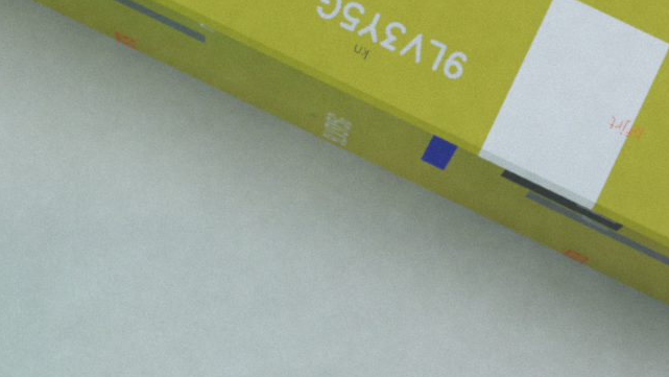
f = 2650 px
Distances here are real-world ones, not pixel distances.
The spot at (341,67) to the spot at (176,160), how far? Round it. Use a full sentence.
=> The Euclidean distance from the spot at (341,67) to the spot at (176,160) measures 4cm.
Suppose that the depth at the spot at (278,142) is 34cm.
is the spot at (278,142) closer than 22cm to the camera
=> no
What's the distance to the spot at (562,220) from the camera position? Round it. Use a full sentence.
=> The depth of the spot at (562,220) is 32cm.
